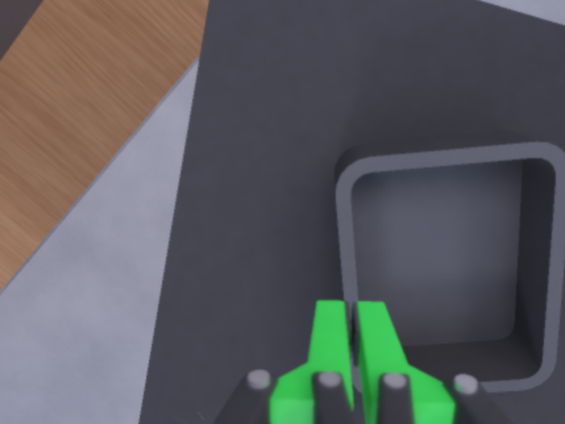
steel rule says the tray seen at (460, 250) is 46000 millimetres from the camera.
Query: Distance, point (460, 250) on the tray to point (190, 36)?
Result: 707 millimetres or so.
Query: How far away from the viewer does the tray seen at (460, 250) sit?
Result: It looks closer to 267 millimetres, so I'd double-check that 46000 millimetres.
